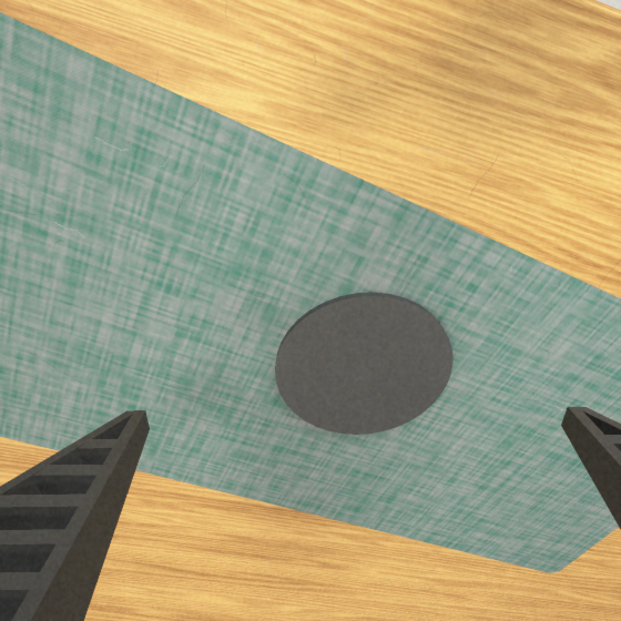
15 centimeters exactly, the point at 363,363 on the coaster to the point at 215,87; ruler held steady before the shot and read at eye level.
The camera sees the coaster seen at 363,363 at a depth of 25.1 centimeters.
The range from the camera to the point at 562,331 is 24.8 centimeters.
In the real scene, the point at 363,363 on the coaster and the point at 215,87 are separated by 15 centimeters, point to point.
